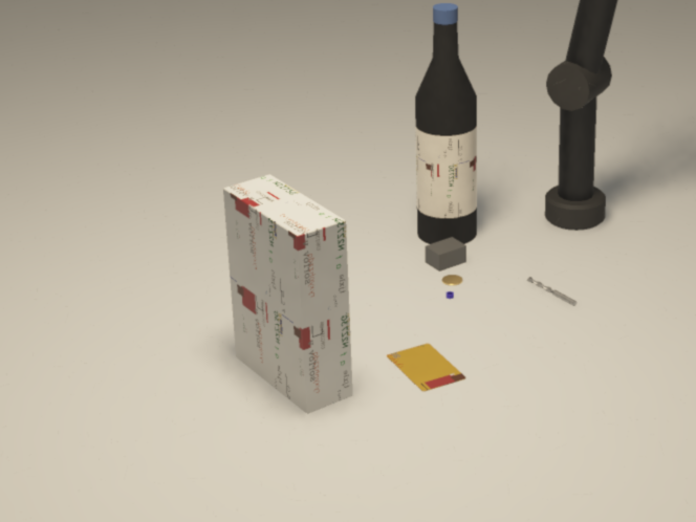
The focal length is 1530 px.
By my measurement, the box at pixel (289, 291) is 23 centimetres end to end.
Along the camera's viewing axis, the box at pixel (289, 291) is 150 centimetres out.
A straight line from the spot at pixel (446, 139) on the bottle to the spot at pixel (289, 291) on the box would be 39 centimetres long.
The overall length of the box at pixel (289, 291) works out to 23 centimetres.
